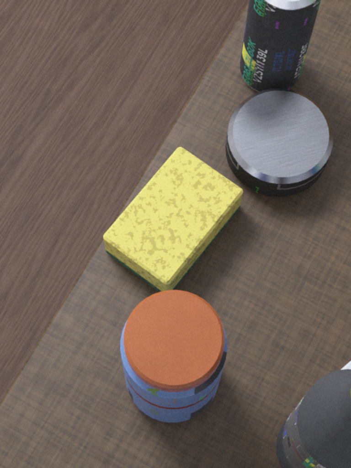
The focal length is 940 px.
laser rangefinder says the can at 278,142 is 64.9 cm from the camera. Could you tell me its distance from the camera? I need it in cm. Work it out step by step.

Depth = 64.9 cm (from the question)
No estimate is needed, so the answer is 64.9 cm.
